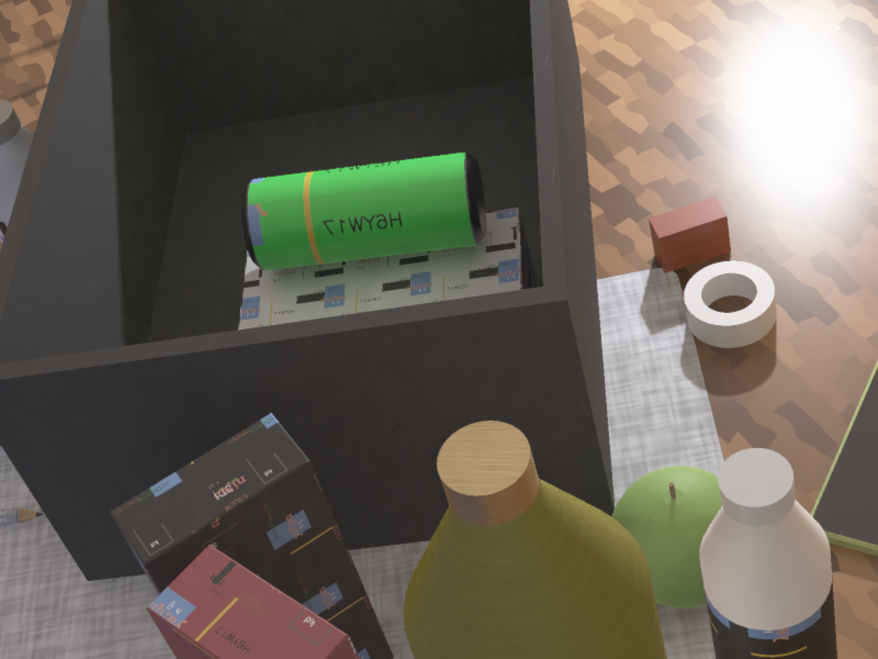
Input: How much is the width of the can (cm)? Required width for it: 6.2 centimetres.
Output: I'd say 5.2 centimetres.
